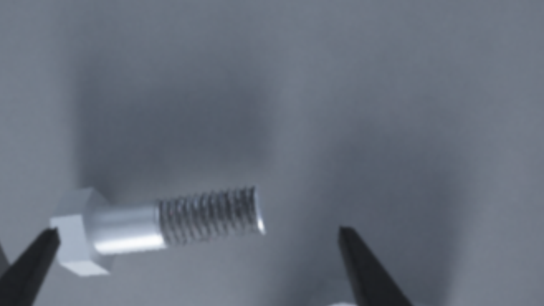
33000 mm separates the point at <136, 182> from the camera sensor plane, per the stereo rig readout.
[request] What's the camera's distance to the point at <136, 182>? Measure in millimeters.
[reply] That 33000 mm doesn't fit this picture. I'd estimate 203 mm.
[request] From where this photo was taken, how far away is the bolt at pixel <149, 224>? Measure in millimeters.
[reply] 178 mm.
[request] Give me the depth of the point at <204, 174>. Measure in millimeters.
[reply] 201 mm.
